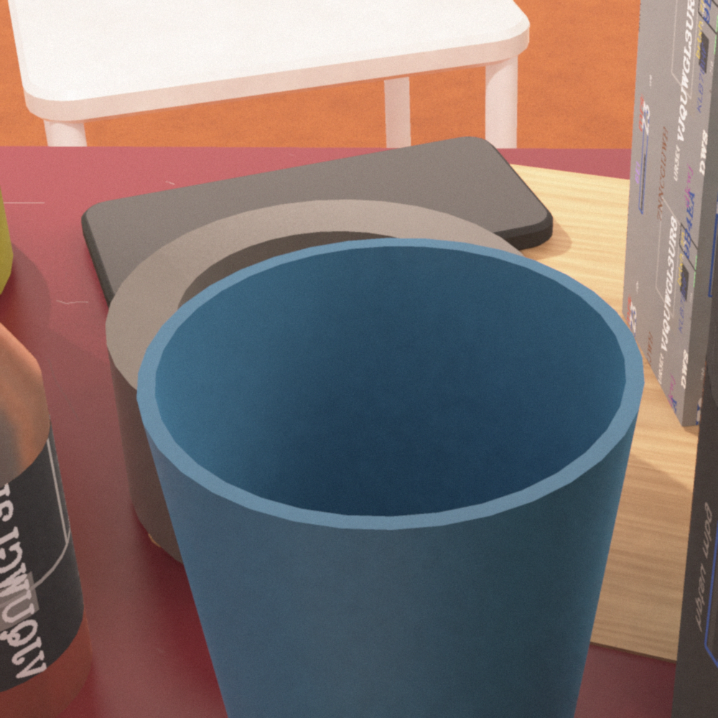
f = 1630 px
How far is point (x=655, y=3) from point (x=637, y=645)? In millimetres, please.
164
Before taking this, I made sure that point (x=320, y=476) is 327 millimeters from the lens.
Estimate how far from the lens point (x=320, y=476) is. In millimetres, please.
327
